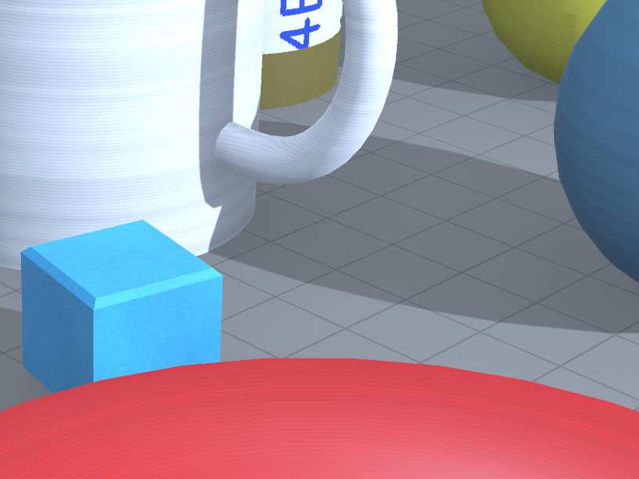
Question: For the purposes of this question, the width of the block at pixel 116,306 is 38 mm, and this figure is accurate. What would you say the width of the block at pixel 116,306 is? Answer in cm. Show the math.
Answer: Real span = 3.8 cm (as stated)
Answer: 3.8 cm
